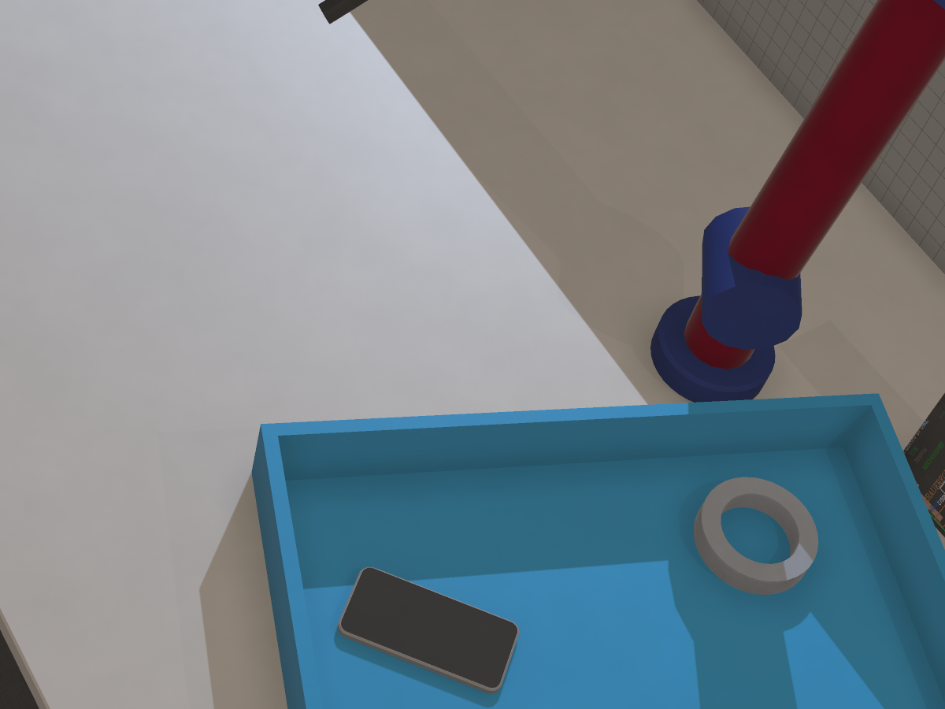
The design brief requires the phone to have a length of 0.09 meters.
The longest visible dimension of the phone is 0.15 meters.
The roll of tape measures 0.11 meters across.
